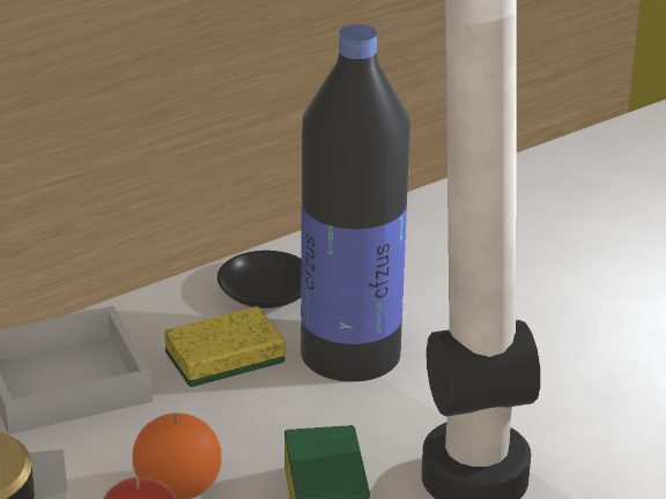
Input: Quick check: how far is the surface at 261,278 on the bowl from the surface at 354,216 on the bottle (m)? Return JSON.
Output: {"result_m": 0.24}
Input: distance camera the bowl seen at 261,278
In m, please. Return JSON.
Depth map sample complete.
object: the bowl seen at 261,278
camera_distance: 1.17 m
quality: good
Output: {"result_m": 1.17}
